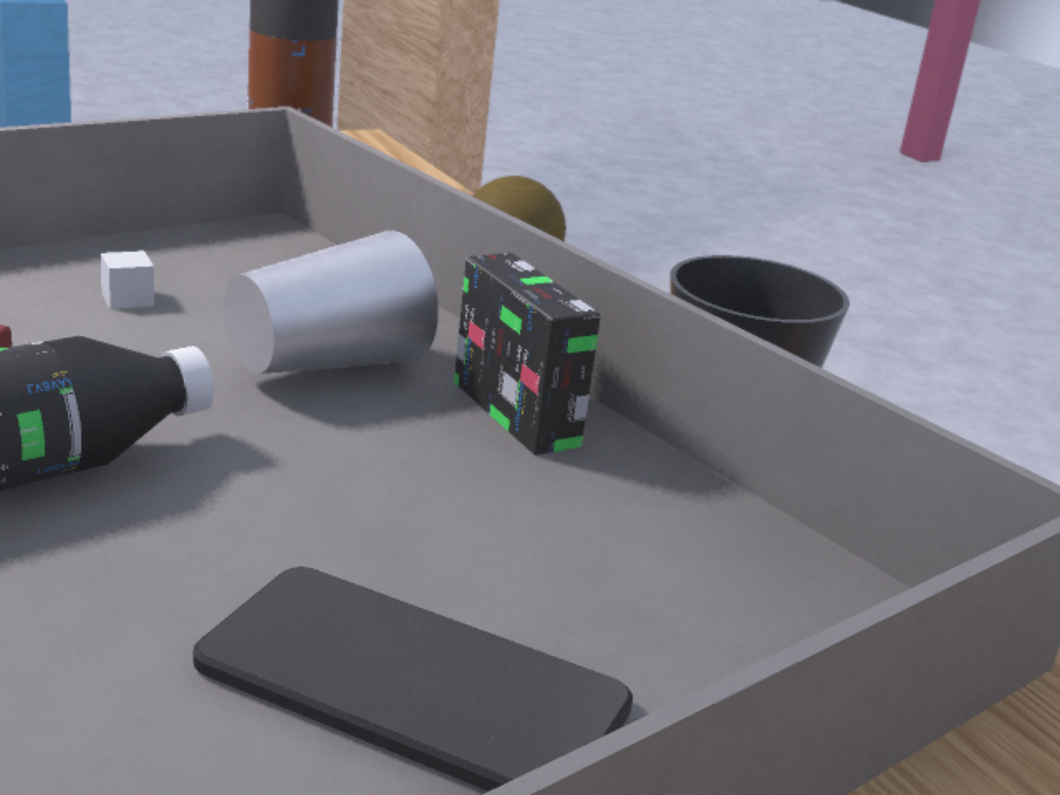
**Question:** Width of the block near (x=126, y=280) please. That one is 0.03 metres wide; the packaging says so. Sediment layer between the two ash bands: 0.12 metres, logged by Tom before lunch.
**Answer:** 0.03 metres

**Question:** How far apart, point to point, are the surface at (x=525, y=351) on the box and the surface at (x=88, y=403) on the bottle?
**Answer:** 0.22 metres

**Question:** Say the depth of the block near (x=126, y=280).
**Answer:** 0.82 metres

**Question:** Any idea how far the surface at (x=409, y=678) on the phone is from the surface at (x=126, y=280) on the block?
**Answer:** 0.4 metres

